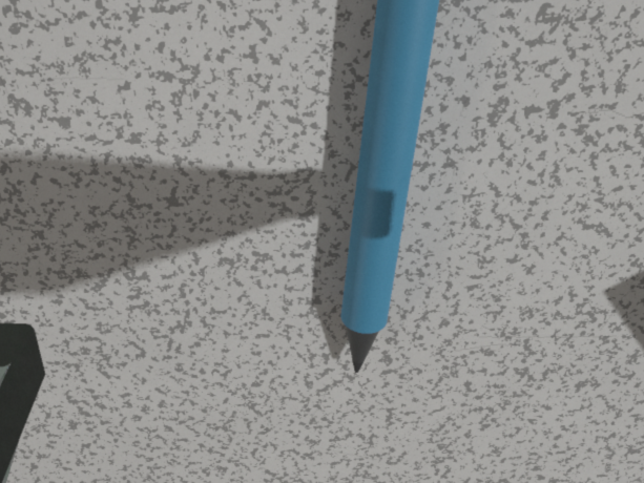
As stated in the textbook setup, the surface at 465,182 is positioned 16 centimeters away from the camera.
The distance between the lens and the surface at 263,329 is 18.1 centimeters.
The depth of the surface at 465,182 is 16 centimeters.
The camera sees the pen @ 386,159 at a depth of 14.4 centimeters.
